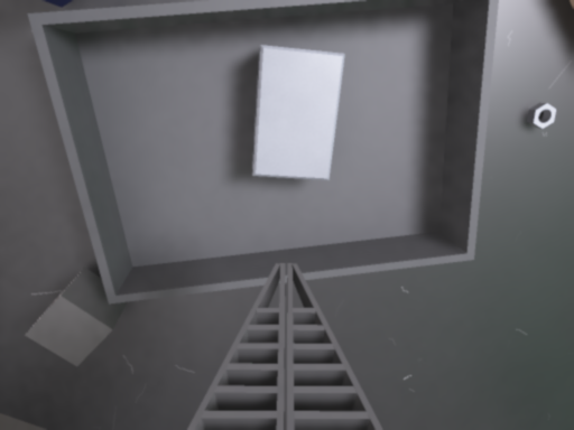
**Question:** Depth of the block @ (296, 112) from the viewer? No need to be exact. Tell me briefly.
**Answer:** Maybe 8 inches.

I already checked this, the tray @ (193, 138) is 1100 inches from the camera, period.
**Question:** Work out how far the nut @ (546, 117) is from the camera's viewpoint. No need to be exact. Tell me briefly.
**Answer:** Estimated at 9 inches.

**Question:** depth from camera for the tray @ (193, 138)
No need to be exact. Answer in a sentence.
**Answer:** It looks closer to 9 inches, so I'd double-check that 1100 inches.

